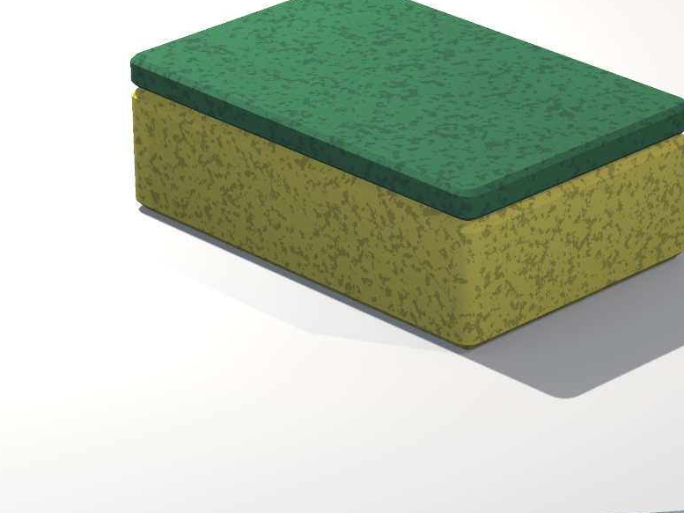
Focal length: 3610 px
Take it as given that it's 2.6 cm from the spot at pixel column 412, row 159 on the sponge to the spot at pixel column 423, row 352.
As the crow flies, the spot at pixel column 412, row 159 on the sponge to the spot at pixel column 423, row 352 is 2.6 cm.
